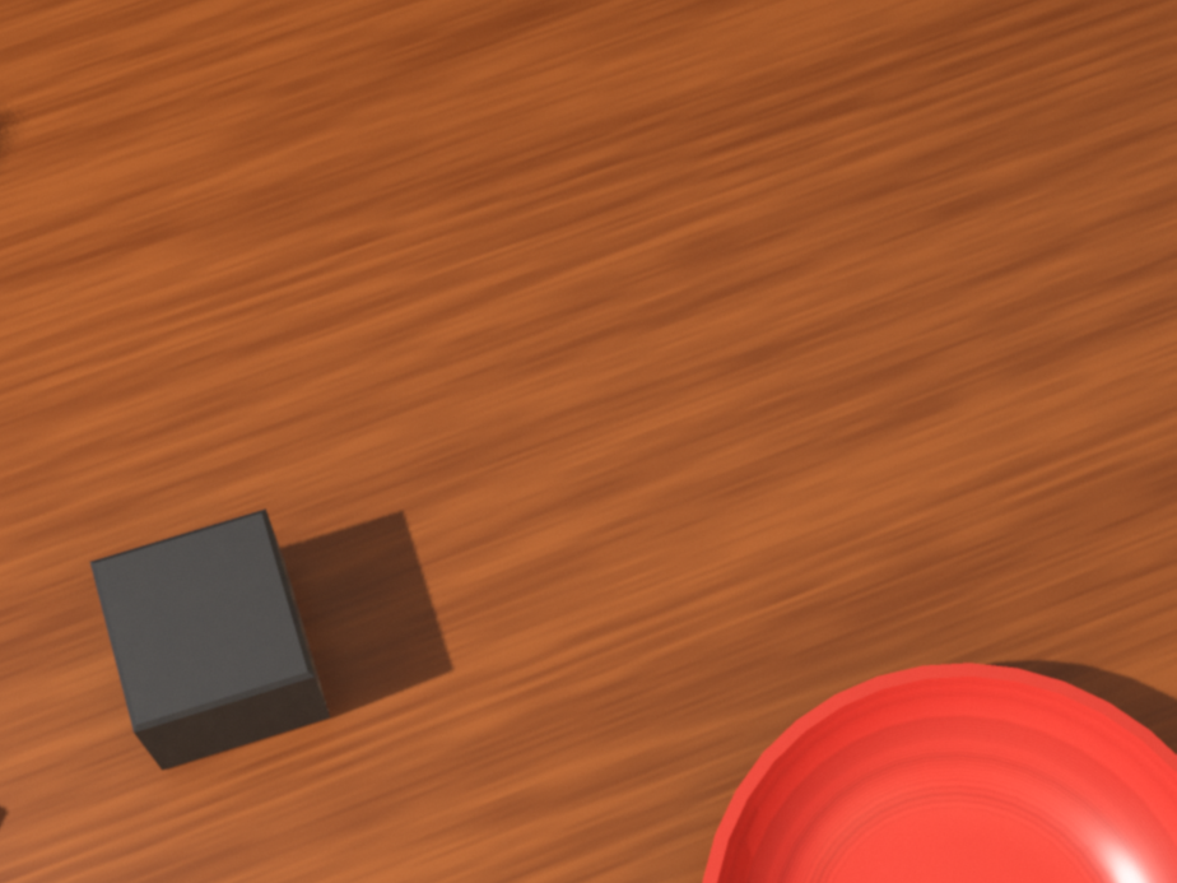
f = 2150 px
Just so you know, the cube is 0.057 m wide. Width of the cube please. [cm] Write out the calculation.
Actual size ~ 5.7 cm (your figure)
Answer: 5.7 cm
